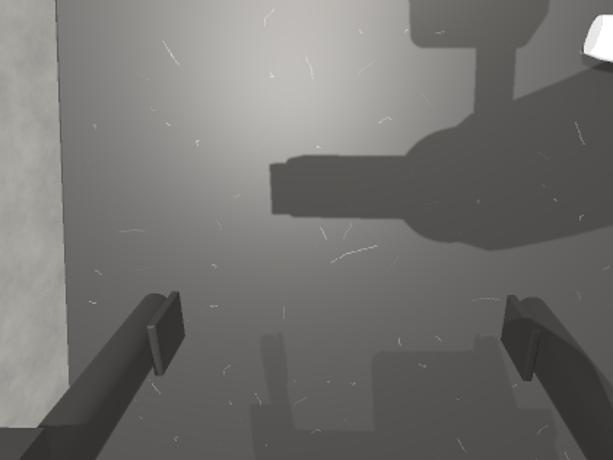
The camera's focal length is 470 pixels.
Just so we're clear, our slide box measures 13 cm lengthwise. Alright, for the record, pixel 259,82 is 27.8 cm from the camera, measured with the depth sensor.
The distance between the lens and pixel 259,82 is 27.8 cm.
